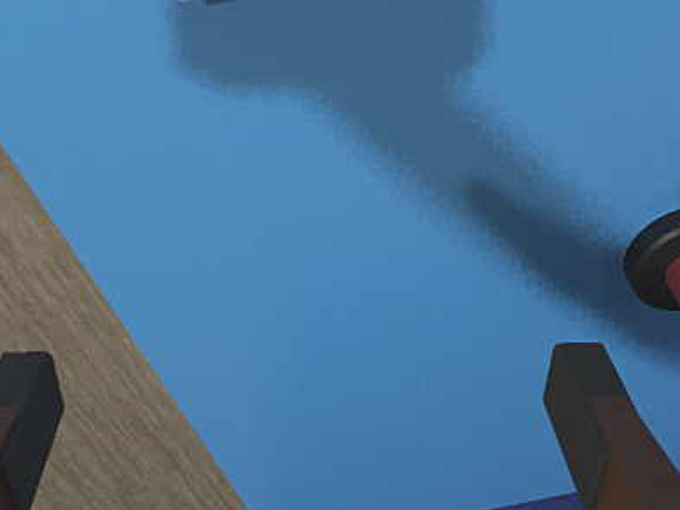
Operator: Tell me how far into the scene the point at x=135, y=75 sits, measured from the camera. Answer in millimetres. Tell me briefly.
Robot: The point at x=135, y=75 sits about 455 mm away.
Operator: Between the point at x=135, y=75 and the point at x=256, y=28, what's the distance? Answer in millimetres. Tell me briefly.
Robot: Around 81 mm, point to point.
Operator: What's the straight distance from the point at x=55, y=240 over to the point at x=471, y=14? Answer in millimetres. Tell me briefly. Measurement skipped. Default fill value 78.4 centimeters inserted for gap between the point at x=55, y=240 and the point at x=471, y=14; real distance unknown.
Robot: About 1377 mm, straight-line.
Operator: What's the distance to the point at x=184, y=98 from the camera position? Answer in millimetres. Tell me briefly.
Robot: That's 468 mm.
